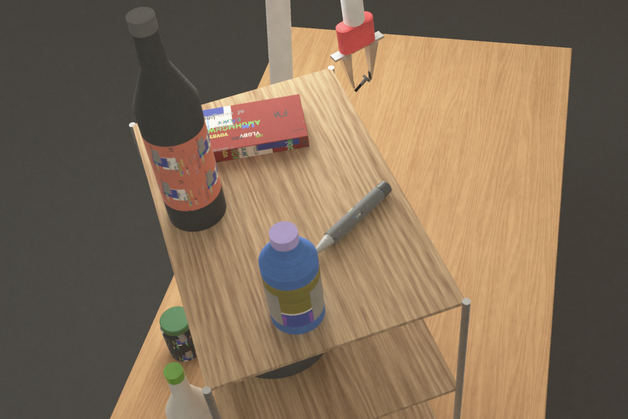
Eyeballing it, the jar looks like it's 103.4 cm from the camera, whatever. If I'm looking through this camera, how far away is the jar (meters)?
Around 1.532 m.
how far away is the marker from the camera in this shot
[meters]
Around 1.007 m.
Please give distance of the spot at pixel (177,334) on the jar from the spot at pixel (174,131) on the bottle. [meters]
Around 0.707 m.
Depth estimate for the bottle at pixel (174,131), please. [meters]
Around 0.911 m.
